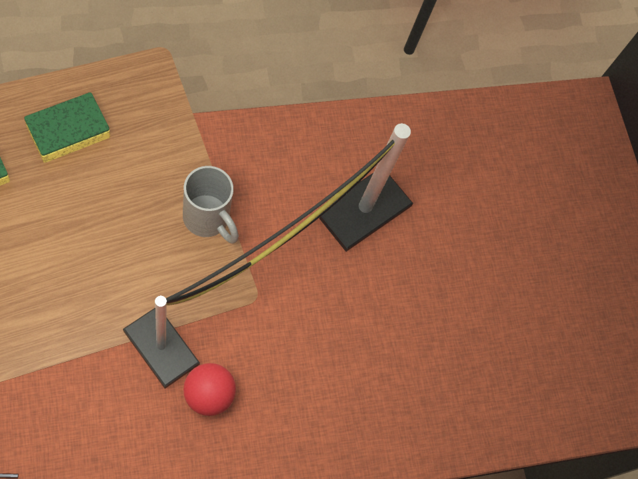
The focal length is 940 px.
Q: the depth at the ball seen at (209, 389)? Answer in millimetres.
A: Around 1161 millimetres.
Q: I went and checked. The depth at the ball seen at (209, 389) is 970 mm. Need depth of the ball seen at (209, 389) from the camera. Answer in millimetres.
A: The camera is 970 millimetres from the ball seen at (209, 389).
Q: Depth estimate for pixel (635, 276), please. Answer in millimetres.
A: 1157 millimetres.
